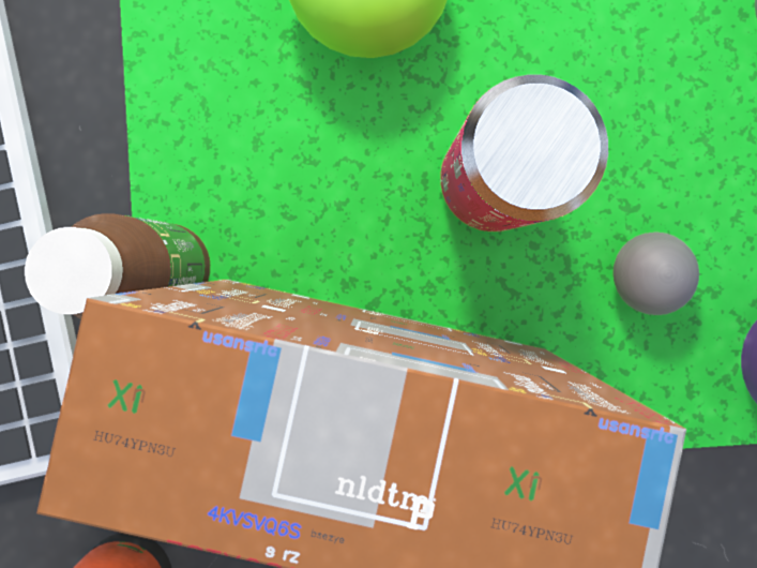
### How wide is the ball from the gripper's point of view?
3.8 centimetres.

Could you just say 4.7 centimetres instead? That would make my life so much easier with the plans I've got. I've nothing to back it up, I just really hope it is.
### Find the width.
3.8 centimetres.

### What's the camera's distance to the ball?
41.2 centimetres.

